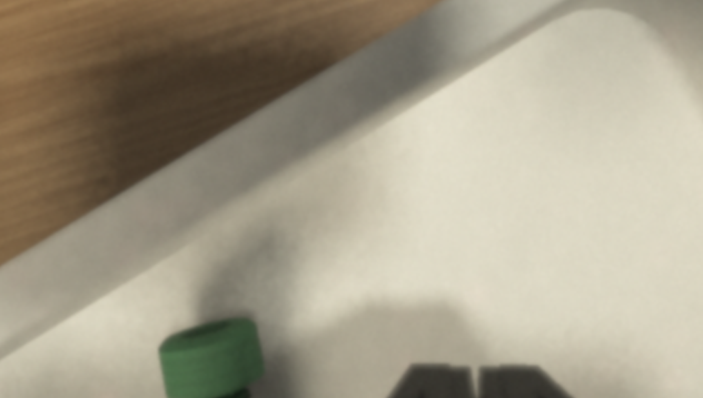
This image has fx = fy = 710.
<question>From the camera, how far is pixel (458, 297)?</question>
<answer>The depth is 12.4 cm.</answer>
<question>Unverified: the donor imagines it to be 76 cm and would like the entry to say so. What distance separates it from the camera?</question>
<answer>Its depth is about 12.4 cm.</answer>
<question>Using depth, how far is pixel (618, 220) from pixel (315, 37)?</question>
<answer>About 6.3 cm apart.</answer>
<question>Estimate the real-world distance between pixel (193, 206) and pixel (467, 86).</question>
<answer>It comes to 6.5 cm.</answer>
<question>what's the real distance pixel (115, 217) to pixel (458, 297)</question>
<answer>roughly 6.8 cm</answer>
